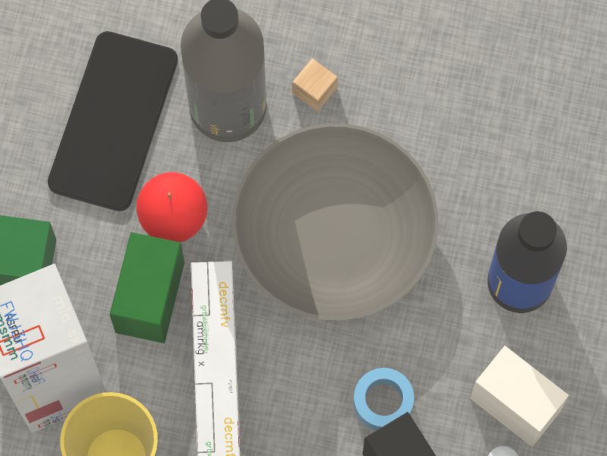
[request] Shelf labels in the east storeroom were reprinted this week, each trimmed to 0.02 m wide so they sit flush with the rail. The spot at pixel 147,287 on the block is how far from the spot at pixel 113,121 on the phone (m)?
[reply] Taking depth into account, the spot at pixel 113,121 on the phone and the spot at pixel 147,287 on the block are 0.18 m apart.
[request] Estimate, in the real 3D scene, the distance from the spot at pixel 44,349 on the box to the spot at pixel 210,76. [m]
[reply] The Euclidean distance from the spot at pixel 44,349 on the box to the spot at pixel 210,76 measures 0.28 m.
